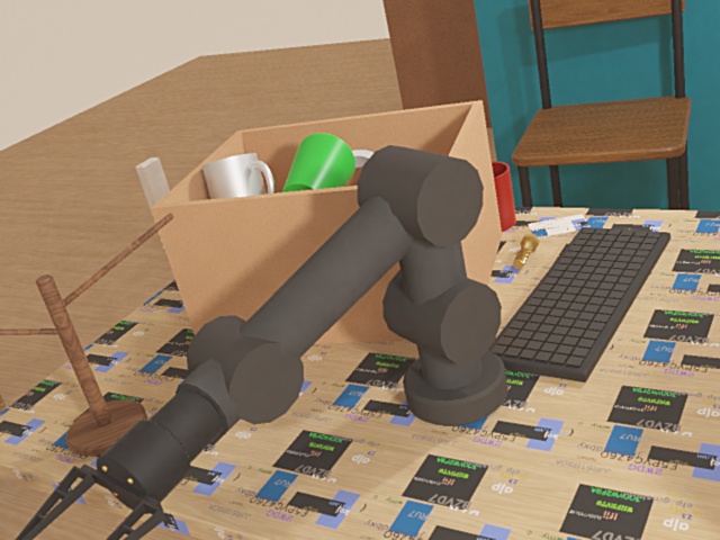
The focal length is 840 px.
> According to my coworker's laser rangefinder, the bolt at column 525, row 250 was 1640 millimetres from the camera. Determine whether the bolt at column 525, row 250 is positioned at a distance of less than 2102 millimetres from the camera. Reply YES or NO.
YES
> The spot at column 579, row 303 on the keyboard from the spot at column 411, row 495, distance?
The 3D distance between the spot at column 579, row 303 on the keyboard and the spot at column 411, row 495 comes to 497 millimetres.
